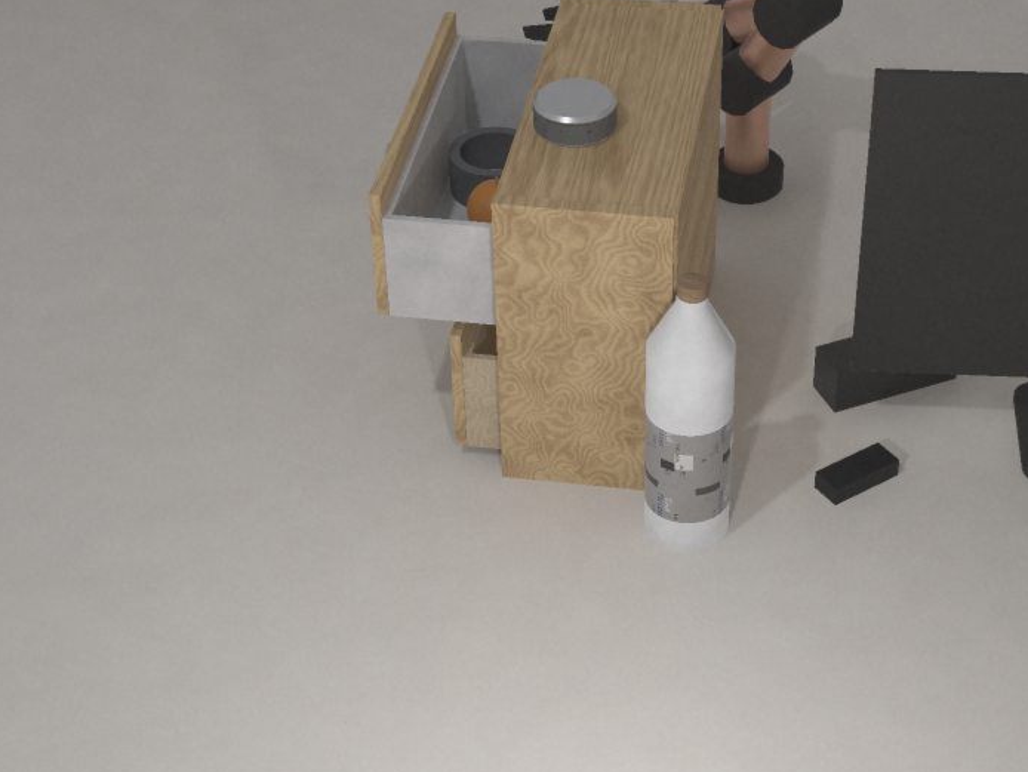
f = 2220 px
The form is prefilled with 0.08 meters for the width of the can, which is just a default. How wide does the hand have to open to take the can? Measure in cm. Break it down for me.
Distance ≈ 222.6 cm
Edge pixels: (533, 113), (615, 113)
Size in the image = 615 - 533 = 82 px
Physical size = distance × size in the image / focal length = 222.6 × 82 / 2220 = 8.2 cm
